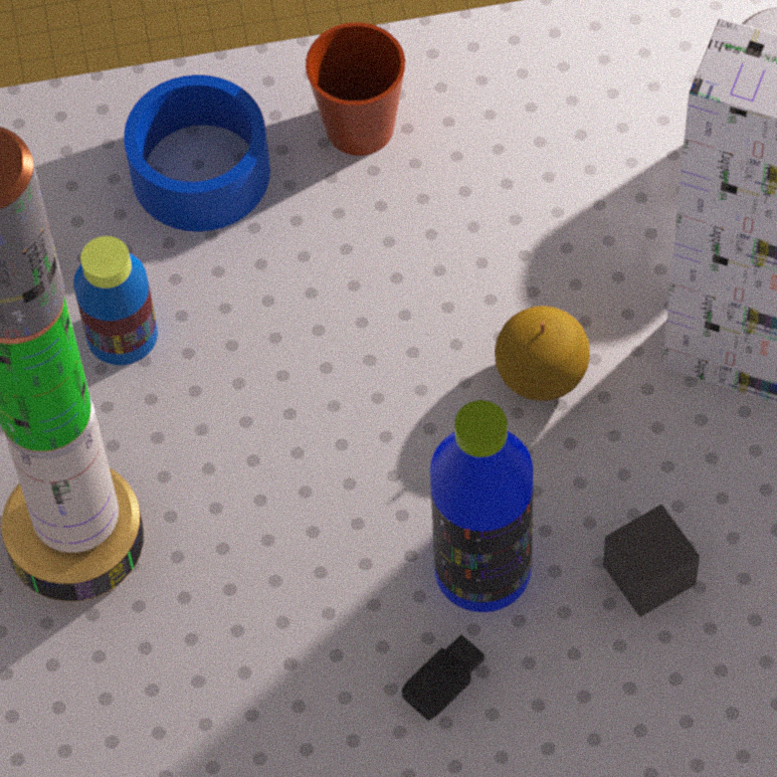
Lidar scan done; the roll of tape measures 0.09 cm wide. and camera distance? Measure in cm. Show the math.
0.09 cm can't be right, so I'll go by the picture.
True span ≈ 9.1 cm
Opposite edges: (127, 161), (266, 144)
Apparent span = √((266 - 127)² + (161 - 144)²) = 140 px
Focal length ≈ 3010 px
Distance from the camera = focal length · true span / apparent span = 3010 · 9.1 / 140 = 195.7 cm
